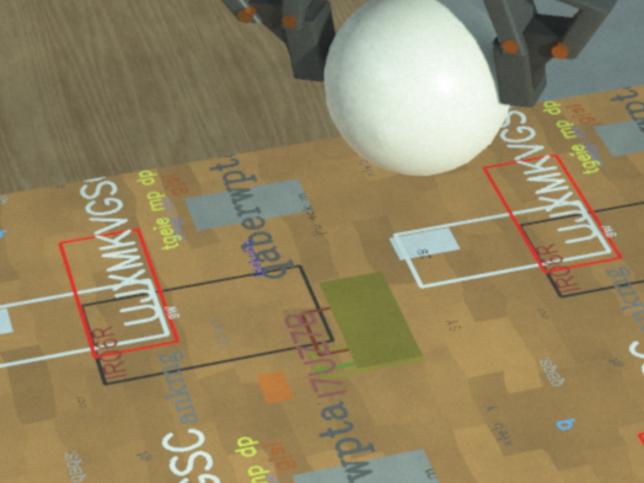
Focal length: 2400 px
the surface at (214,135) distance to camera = 301.2 centimetres
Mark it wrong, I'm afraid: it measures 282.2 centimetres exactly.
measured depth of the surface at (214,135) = 282.2 centimetres
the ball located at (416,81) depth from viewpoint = 64.7 centimetres
